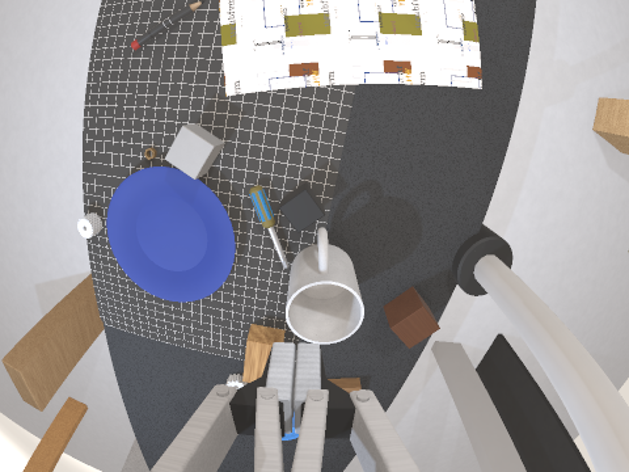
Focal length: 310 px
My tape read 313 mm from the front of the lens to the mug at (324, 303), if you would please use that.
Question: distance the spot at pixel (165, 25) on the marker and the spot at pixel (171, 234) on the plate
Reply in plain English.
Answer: As the crow flies, the spot at pixel (165, 25) on the marker to the spot at pixel (171, 234) on the plate is 206 mm.

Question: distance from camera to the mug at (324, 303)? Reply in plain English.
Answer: The depth of the mug at (324, 303) is 313 mm.

